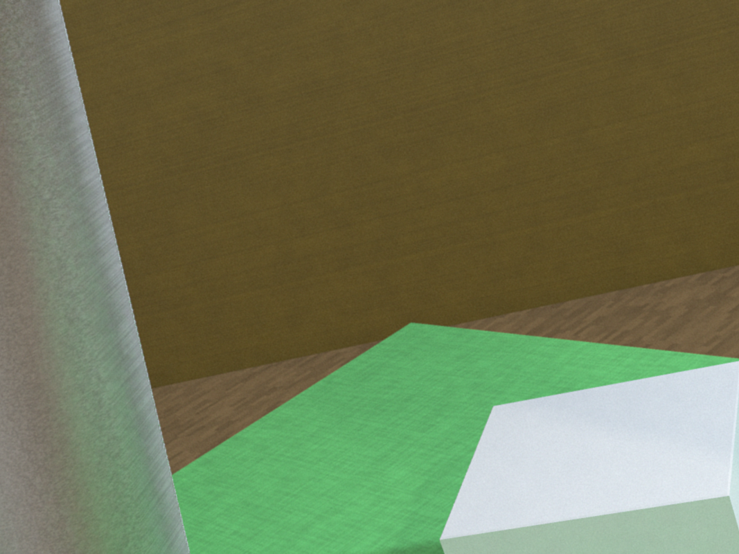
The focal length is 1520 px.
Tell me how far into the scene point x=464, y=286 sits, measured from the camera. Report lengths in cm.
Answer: 368.1 cm.
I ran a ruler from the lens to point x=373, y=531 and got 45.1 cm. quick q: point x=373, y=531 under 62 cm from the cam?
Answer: Yes.
